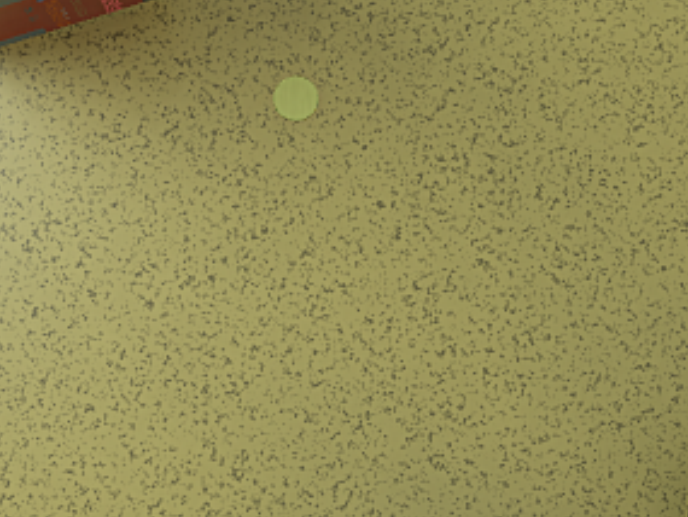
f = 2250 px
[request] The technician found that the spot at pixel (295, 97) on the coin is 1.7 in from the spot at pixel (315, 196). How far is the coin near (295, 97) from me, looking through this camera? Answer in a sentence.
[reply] The camera is 37.6 in from the coin near (295, 97).
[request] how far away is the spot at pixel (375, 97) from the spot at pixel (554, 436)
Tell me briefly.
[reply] 6.4 in
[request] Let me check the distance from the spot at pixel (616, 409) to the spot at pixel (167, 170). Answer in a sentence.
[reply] It comes to 8.4 in.
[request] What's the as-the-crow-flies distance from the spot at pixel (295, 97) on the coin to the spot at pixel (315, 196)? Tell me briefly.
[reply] Straight line: 1.7 in.
